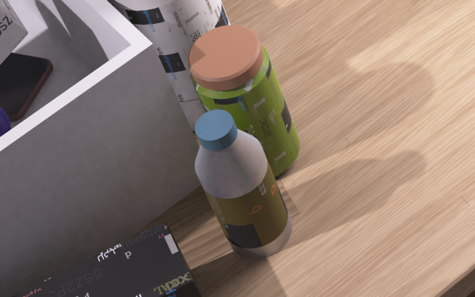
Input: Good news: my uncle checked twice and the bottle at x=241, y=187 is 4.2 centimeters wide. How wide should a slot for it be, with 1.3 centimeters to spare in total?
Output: 5.5 centimeters.
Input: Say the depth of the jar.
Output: 88.7 centimeters.
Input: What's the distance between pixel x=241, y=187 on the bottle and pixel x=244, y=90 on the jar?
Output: 6.3 centimeters.
